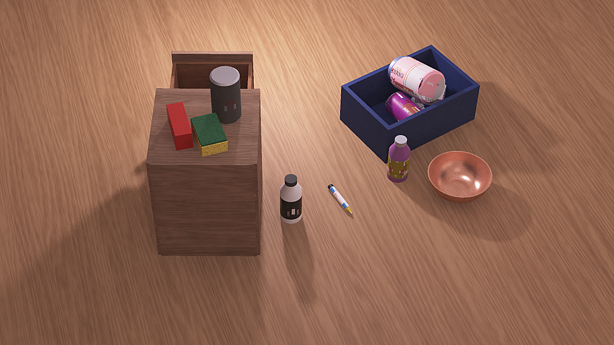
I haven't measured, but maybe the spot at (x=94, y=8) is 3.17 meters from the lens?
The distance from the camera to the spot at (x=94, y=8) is 3.21 meters.
